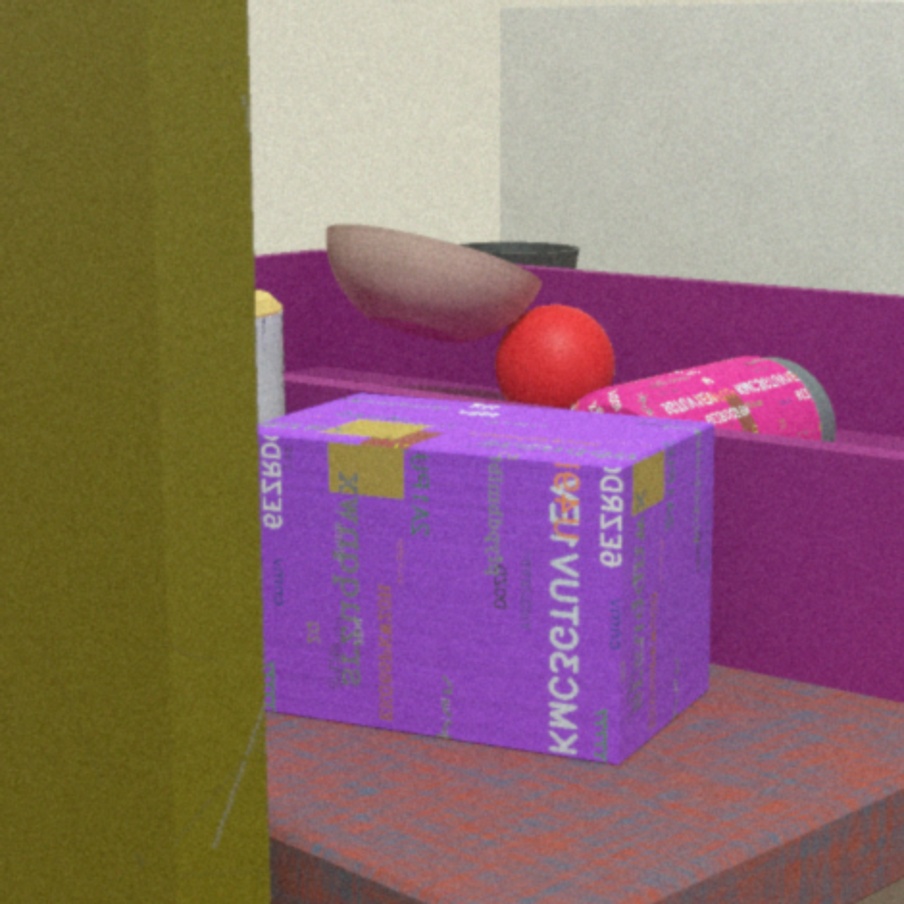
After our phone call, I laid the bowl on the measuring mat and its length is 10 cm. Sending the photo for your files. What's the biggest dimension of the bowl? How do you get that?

True span ~ 10.0 cm (from the question)
Answer: 10.0 cm
